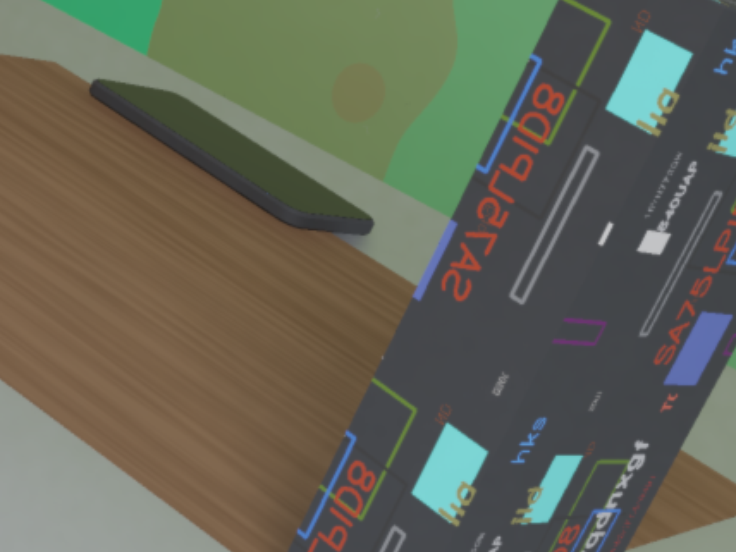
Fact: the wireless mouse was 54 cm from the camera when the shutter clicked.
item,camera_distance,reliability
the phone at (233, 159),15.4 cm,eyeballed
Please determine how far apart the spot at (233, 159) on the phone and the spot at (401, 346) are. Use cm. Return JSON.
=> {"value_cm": 43.9}
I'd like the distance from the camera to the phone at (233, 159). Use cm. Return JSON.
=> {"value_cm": 93.5}
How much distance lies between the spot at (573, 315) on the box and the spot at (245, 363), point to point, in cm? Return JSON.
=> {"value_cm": 22.5}
